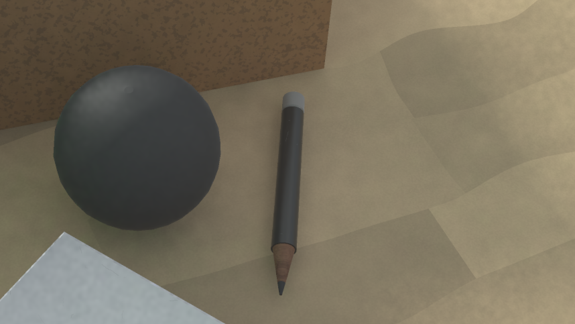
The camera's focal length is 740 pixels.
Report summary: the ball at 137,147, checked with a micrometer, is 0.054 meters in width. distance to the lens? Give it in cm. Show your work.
Actual size ≈ 5.4 cm (as stated)
Opposite edges: (53, 147), (220, 147)
Size in pixels = 220 − 53 = 167 px
Distance from the camera = focal length × actual size ÷ size in pixels = 740 × 5.4 ÷ 167 = 23.9 cm
